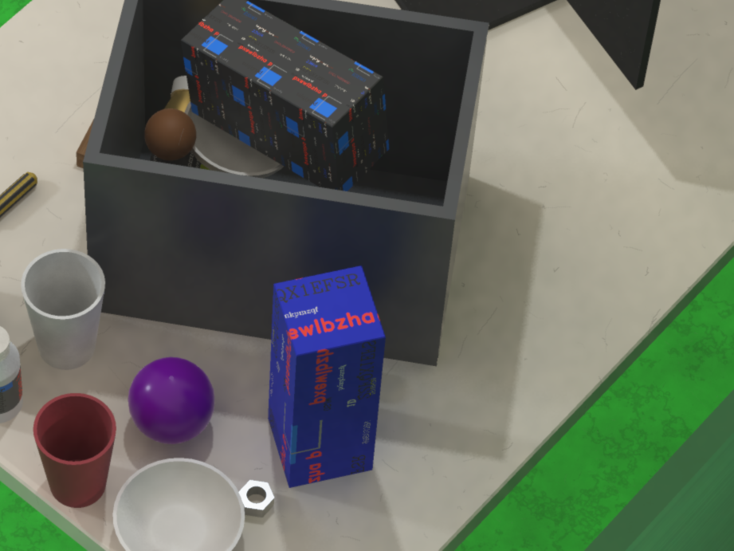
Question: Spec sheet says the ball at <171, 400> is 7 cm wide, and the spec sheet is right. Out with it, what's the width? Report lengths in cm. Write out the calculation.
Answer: Actual size: about 7.0 cm, as given
No estimate is needed, so the answer is 7.0 cm.
